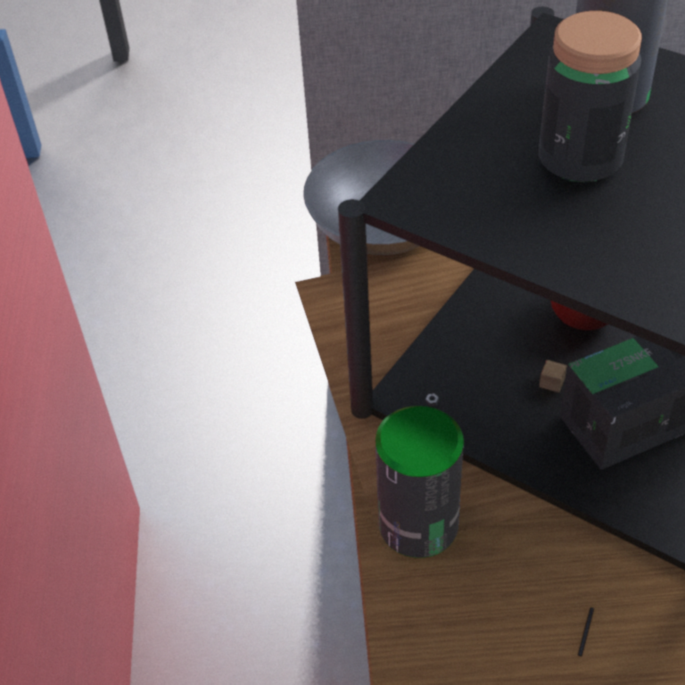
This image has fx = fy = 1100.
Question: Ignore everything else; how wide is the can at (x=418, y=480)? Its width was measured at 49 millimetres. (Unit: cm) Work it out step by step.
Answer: Real size ≈ 4.9 cm (your figure)
There's nothing to calculate: the width is 4.9 cm.
